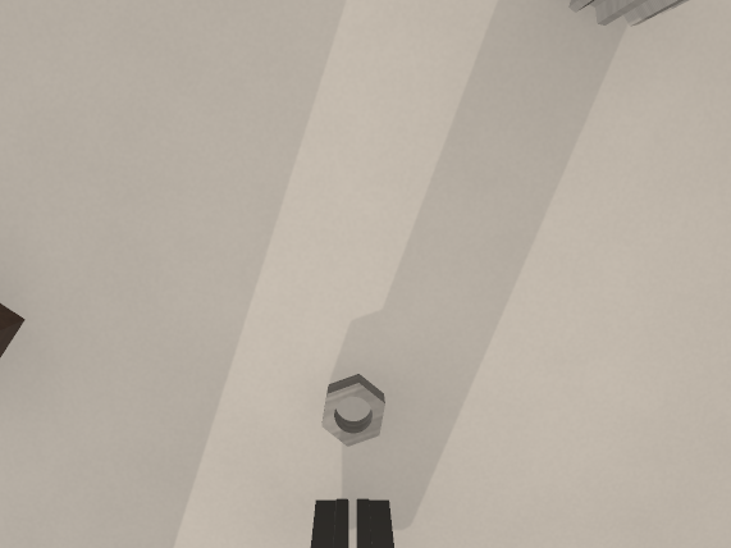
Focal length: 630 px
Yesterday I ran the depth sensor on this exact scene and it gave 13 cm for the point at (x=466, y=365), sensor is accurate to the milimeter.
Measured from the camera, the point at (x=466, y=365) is 13 cm away.
